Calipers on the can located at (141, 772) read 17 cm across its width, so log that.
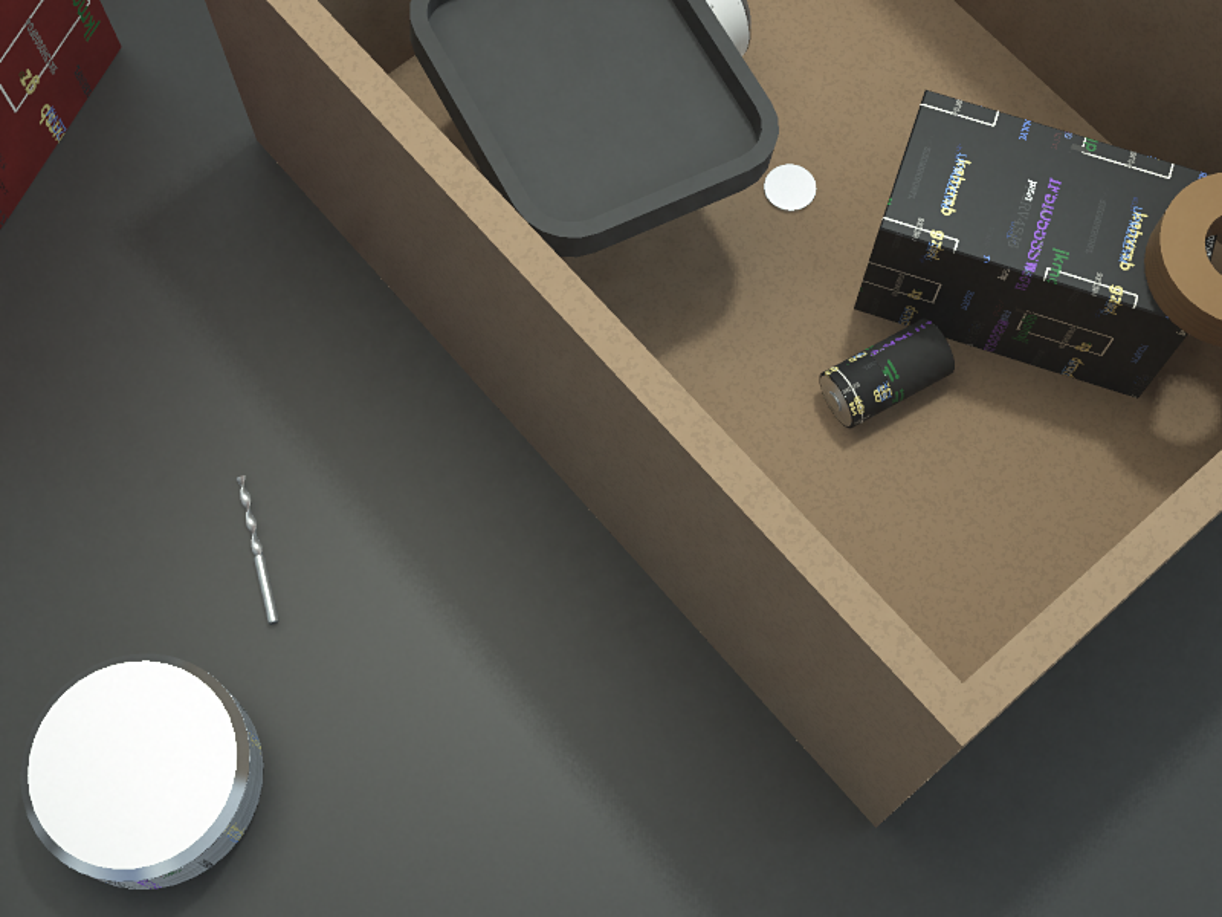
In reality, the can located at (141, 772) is 17 cm wide.
